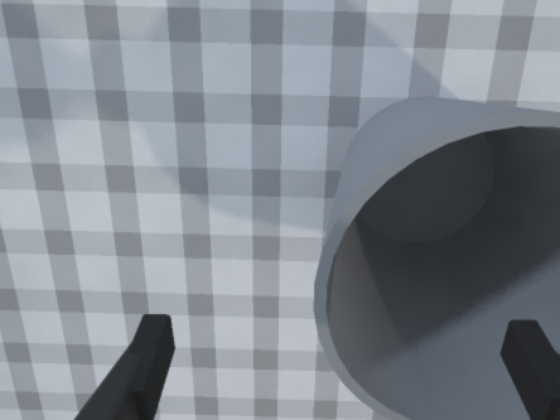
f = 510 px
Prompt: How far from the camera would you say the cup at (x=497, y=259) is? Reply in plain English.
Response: The depth is 18.4 cm.

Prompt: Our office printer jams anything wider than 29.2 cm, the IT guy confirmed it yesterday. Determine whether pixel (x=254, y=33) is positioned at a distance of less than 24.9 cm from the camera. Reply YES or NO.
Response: YES

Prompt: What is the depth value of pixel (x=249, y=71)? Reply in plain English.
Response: Maybe 19.3 cm.

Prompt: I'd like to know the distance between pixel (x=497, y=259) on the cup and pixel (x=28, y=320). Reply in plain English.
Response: It comes to 20.6 cm.

